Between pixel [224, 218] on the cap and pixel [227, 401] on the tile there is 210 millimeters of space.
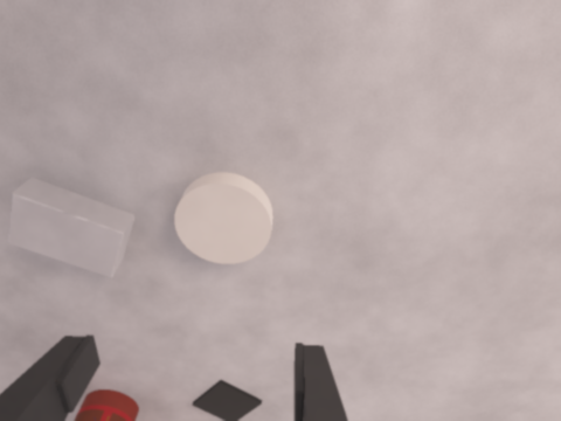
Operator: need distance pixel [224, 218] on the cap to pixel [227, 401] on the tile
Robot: 210 millimeters
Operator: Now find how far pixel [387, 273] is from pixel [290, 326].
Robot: ~89 millimeters
